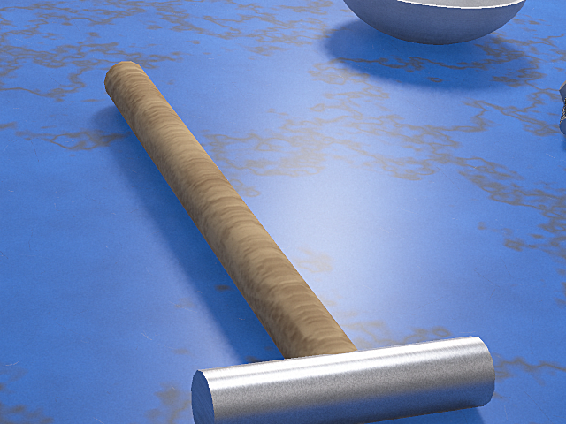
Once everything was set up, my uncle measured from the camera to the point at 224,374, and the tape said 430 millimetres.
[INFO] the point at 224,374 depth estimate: 430 millimetres
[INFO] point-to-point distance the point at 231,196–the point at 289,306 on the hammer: 95 millimetres
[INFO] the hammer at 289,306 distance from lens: 481 millimetres
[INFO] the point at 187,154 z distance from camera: 600 millimetres
